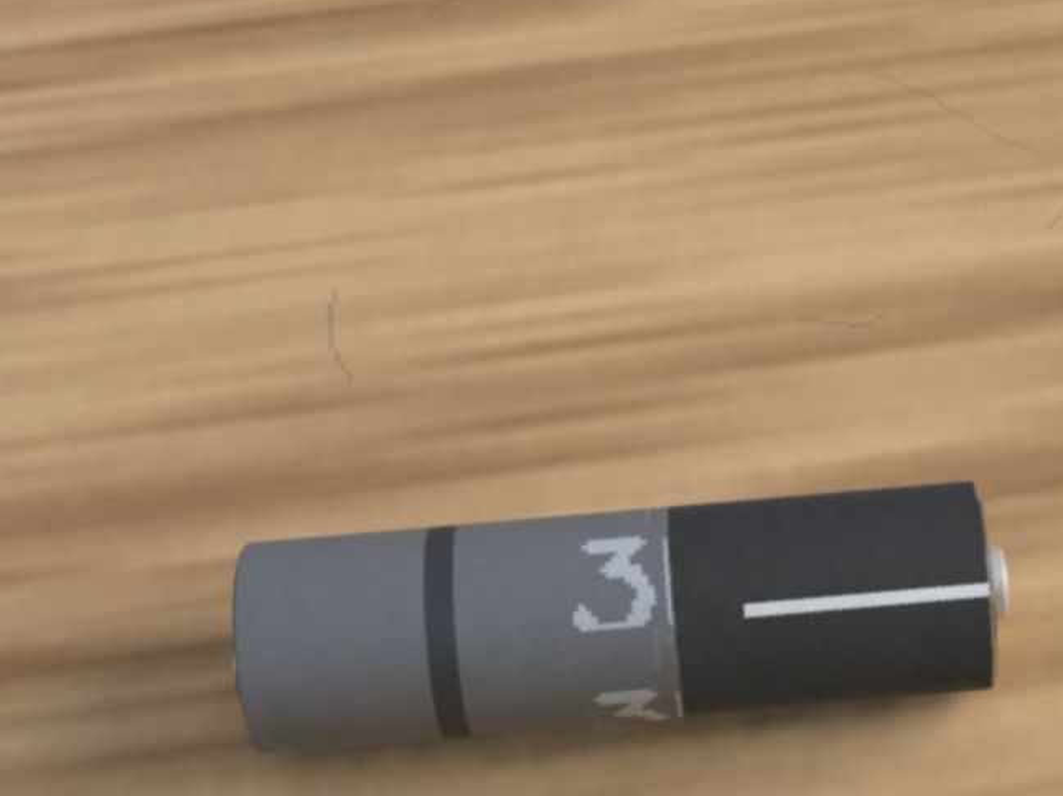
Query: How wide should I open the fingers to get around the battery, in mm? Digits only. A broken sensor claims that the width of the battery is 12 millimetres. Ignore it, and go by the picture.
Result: 14
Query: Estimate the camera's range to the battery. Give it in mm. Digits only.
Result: 180
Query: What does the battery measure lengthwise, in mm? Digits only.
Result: 51
